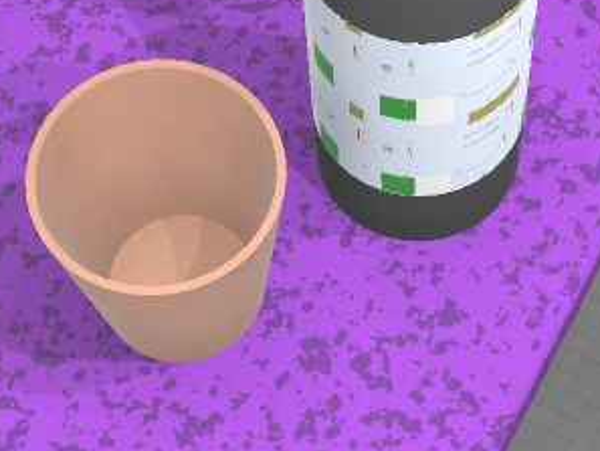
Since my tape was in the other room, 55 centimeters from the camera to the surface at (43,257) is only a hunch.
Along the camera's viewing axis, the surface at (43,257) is 79 centimeters out.
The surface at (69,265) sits 68.5 centimeters from the camera.
